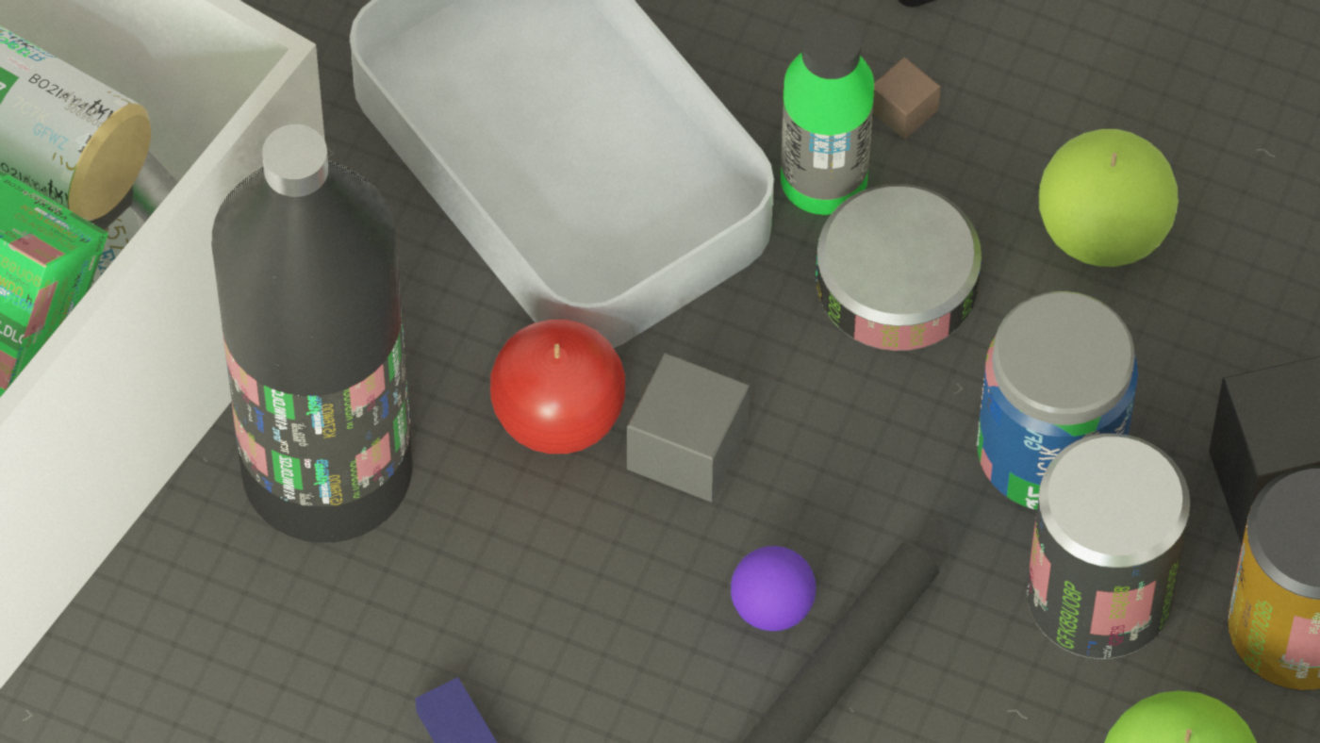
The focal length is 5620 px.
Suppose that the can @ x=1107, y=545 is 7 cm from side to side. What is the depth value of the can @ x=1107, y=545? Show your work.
True size ≈ 7.0 cm (from the question)
Edges: (1033, 536), (1181, 556)
Size in pixels = √((1181 − 1033)² + (556 − 536)²) = 149 px
Distance = focal length × true size ÷ size in pixels = 5620 × 7.0 ÷ 149 = 264.0 cm
